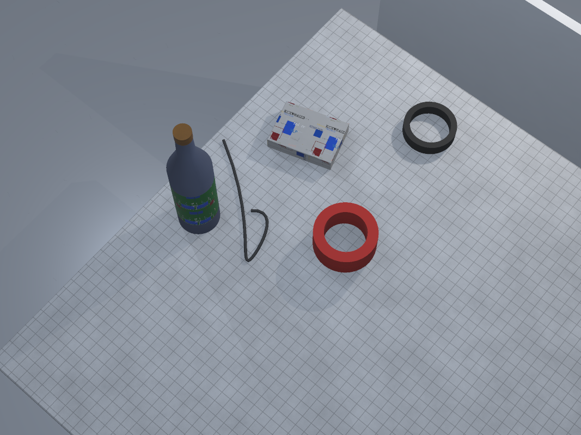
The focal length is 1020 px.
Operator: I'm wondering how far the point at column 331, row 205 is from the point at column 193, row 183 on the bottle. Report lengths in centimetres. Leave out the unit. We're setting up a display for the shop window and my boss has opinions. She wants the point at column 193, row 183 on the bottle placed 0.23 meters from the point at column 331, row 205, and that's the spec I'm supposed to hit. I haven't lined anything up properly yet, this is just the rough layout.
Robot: 27
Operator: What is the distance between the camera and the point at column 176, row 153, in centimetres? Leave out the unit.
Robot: 161
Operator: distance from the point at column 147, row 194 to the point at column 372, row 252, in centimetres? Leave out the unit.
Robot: 92
